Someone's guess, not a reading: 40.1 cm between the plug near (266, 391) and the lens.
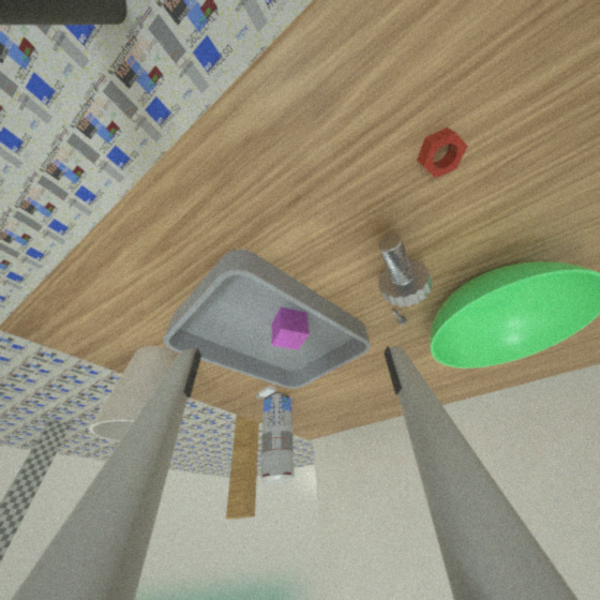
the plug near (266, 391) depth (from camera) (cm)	45.5
